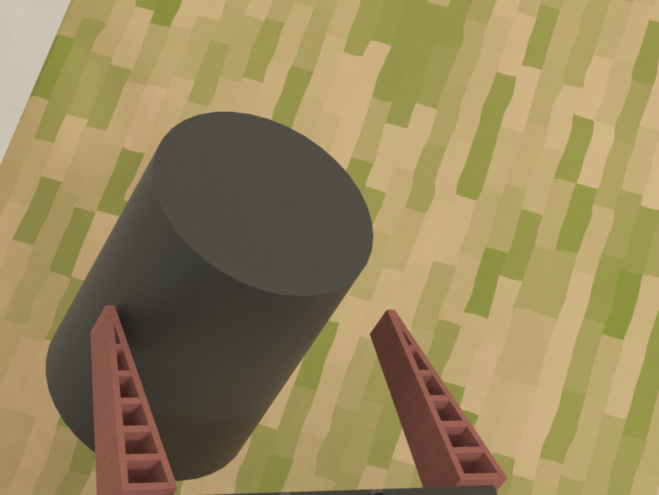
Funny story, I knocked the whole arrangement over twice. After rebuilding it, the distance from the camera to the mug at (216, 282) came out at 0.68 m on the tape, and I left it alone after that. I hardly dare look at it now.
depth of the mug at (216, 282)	0.68 m.
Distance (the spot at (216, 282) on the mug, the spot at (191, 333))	0.024 m.
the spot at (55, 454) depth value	0.827 m.
